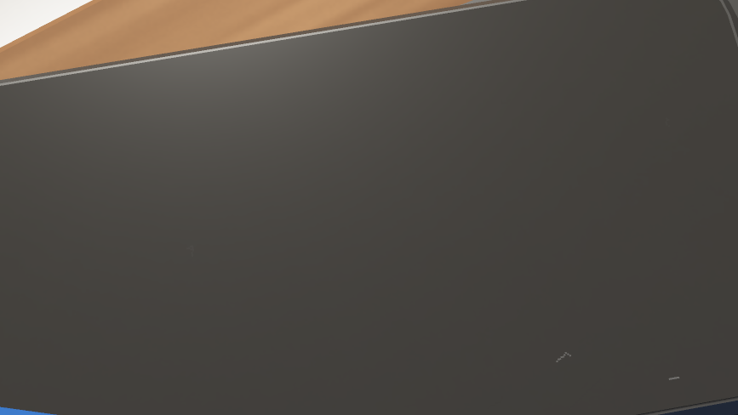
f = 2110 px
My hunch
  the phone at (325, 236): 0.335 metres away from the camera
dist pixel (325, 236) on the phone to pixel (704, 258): 0.055 metres.
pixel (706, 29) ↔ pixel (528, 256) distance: 0.048 metres.
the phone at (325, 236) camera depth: 0.307 metres.
